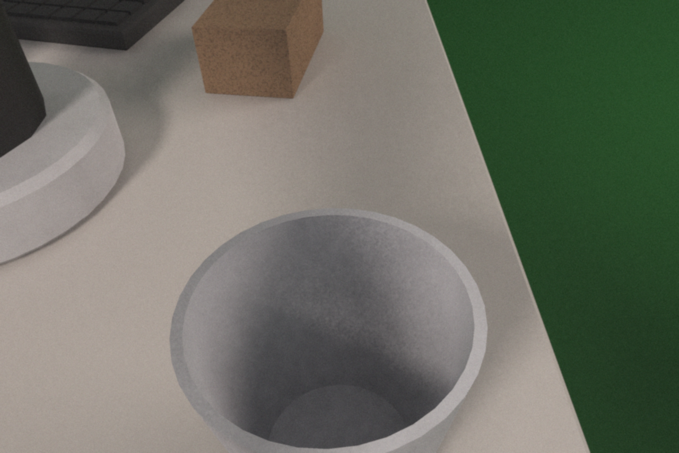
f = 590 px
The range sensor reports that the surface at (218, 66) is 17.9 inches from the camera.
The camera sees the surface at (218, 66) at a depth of 17.9 inches.
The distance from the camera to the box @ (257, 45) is 17.2 inches.
